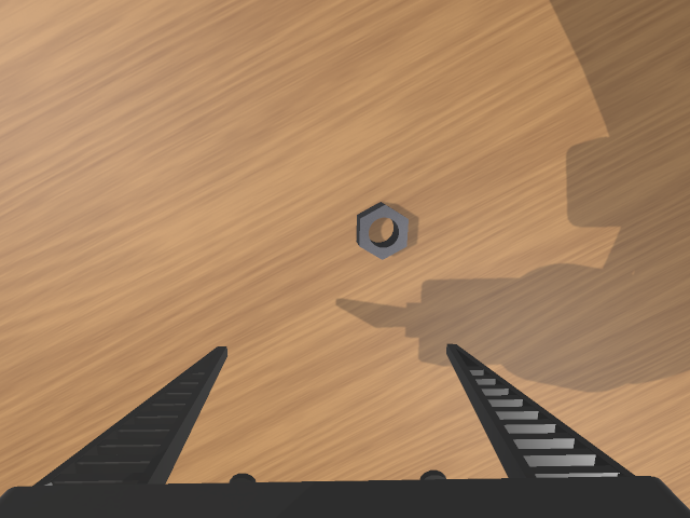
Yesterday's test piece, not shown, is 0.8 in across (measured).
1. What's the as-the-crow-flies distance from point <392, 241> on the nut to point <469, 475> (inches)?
6.9 in
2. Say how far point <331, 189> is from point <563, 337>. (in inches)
6.8 in
